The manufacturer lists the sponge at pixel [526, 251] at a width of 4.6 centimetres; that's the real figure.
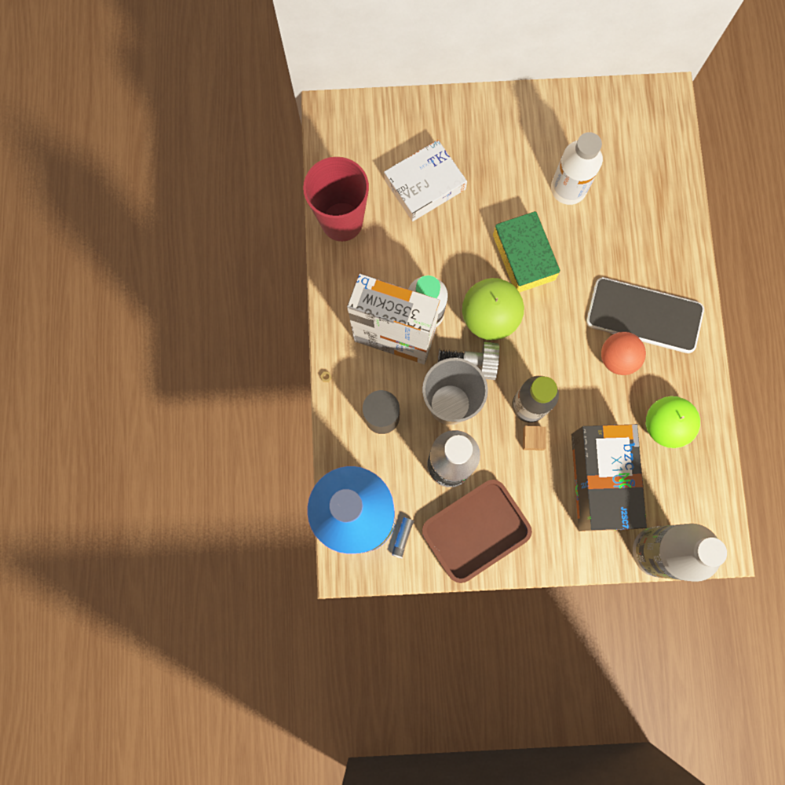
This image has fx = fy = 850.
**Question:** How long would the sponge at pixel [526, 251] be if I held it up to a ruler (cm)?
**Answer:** Approx. 6.9 centimetres.

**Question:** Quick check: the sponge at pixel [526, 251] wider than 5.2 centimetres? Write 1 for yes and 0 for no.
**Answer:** 0

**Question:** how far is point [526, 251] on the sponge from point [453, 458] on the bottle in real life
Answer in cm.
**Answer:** Approx. 24.3 centimetres.

